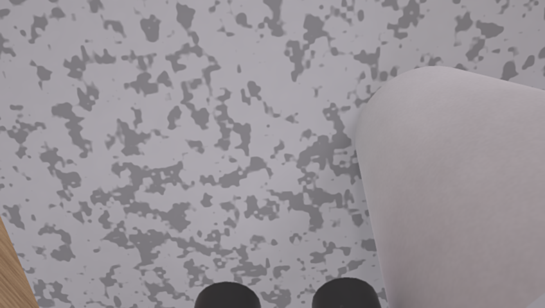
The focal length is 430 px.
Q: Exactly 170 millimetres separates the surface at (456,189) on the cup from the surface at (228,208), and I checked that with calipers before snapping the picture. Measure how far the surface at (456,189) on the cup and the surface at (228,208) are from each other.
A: 170 millimetres.
